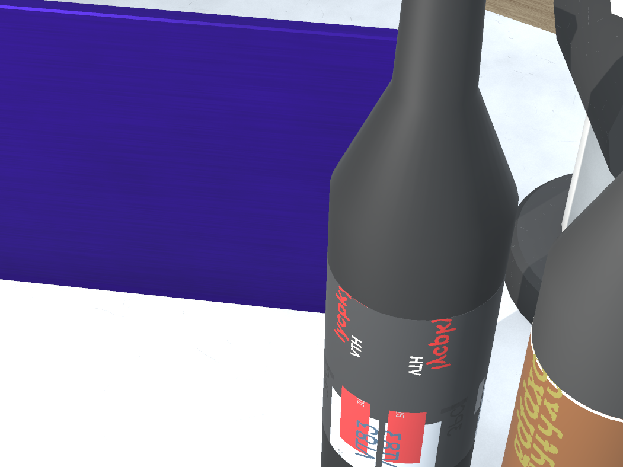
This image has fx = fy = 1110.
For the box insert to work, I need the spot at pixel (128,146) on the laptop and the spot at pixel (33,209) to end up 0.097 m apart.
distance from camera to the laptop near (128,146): 0.562 m
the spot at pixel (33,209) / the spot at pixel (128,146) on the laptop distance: 0.083 m
